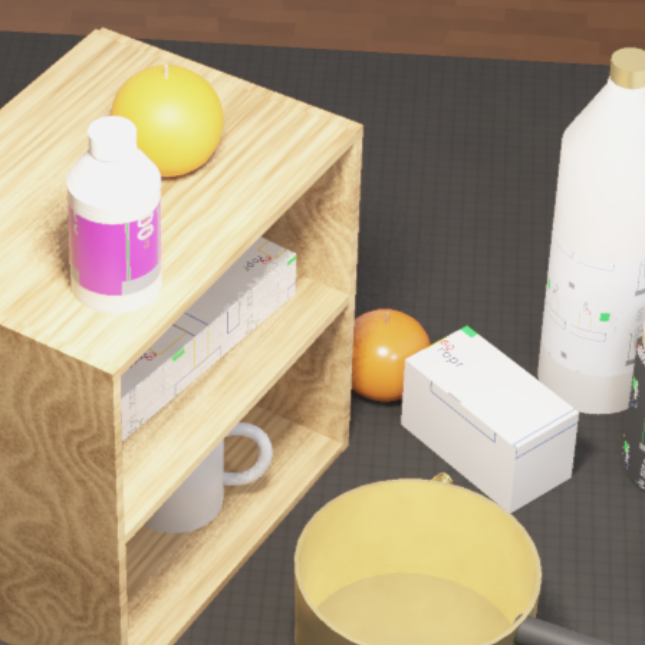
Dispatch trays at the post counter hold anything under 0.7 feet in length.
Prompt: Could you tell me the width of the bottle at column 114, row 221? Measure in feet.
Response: 0.2

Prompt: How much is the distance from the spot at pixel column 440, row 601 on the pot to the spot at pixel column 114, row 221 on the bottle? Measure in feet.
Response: 1.5

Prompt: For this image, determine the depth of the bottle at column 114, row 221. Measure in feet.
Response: 5.4

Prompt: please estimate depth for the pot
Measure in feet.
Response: 6.2

